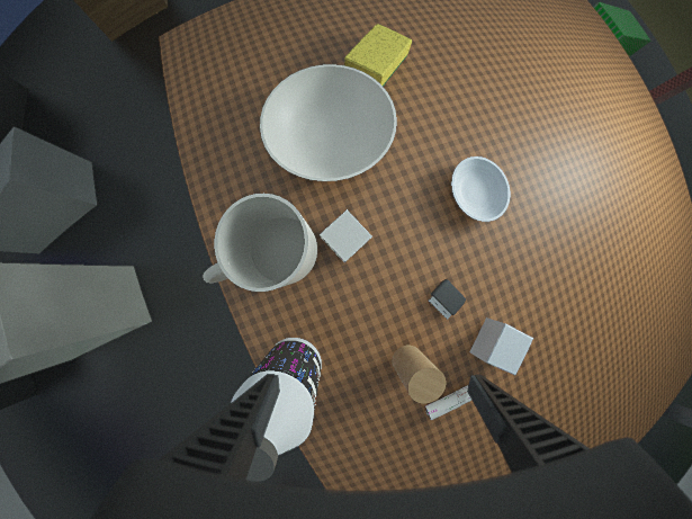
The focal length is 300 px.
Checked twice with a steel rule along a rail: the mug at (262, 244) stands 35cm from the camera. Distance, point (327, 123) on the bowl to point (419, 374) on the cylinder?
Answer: It comes to 31.4cm.
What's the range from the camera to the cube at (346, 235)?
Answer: The depth is 31.7cm.
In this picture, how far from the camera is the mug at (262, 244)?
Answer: It's 35cm.
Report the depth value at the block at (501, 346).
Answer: It's 30.7cm away.
